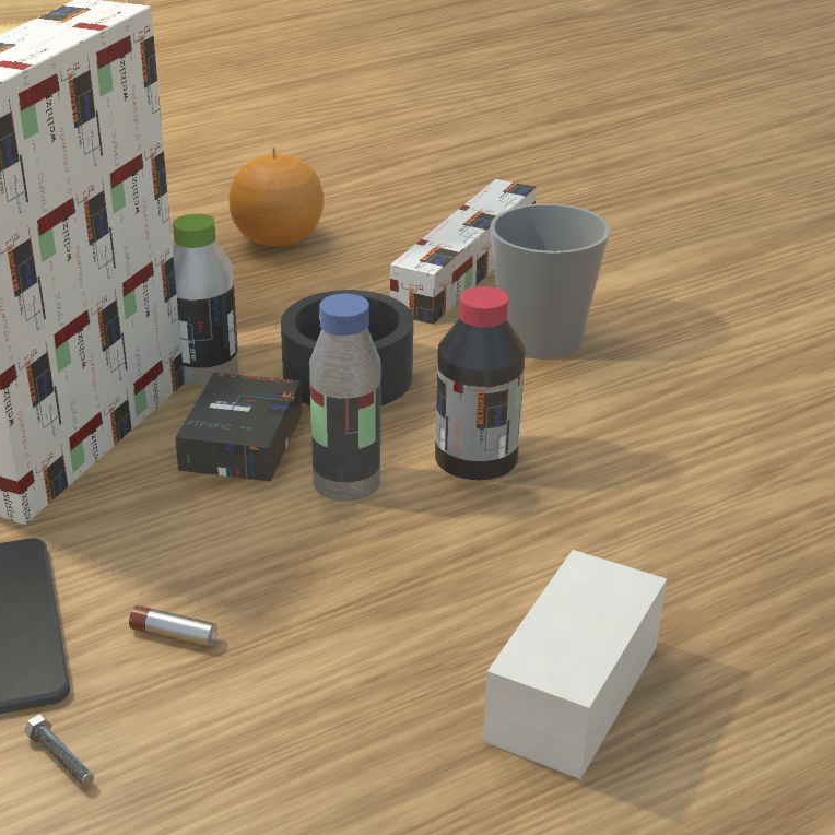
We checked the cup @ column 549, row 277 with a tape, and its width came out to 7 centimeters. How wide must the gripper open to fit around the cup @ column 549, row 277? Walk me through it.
Actual size ≈ 7.0 cm (your figure)
There's nothing to calculate: the width is 7.0 cm.
